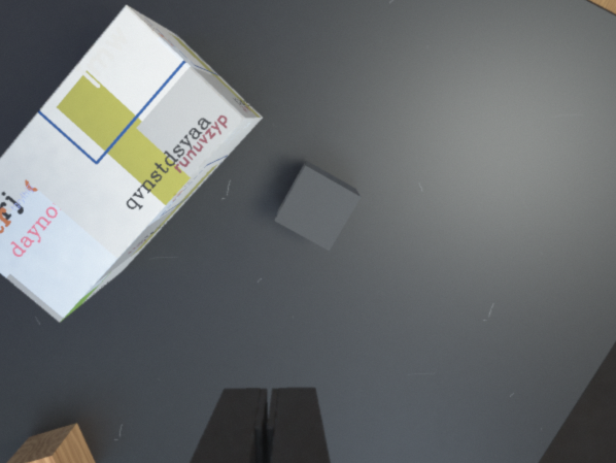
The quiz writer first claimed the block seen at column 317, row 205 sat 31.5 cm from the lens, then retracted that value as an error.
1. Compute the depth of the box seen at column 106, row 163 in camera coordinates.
Estimated at 25 cm.
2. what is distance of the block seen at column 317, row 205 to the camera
Around 31 cm.
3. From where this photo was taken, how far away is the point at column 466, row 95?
About 33.2 cm from the camera.
